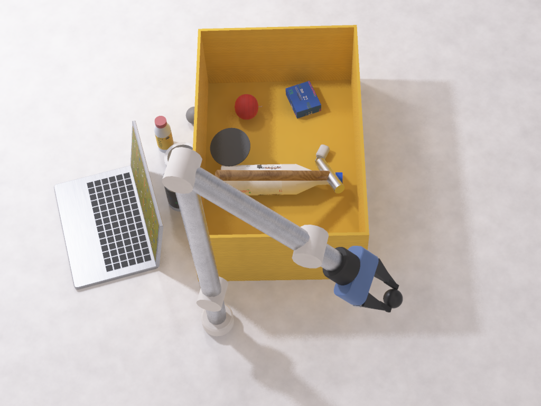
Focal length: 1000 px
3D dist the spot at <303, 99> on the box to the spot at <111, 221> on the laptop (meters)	0.6
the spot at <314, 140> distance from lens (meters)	2.61
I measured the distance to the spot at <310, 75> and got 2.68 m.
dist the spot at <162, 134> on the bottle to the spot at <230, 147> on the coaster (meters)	0.18
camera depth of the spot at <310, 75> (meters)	2.68
